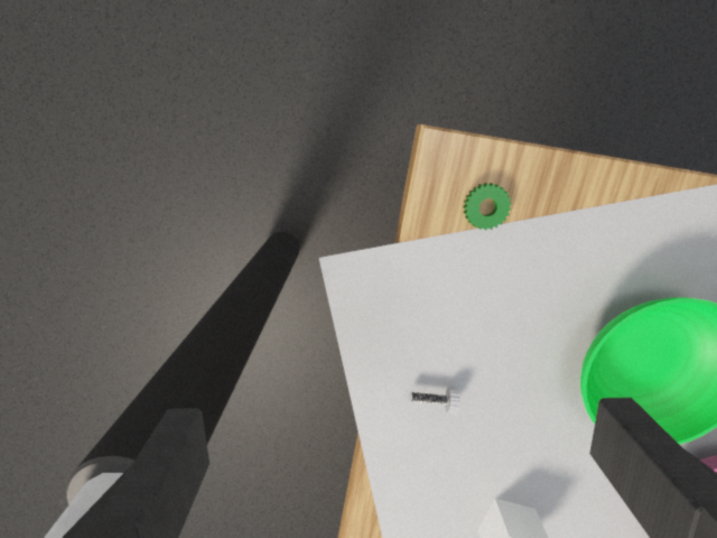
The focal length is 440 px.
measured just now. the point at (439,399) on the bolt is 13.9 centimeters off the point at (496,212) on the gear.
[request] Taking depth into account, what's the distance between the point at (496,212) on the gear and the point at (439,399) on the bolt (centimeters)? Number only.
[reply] 13.9
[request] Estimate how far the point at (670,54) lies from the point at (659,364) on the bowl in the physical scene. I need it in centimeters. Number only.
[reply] 92.1
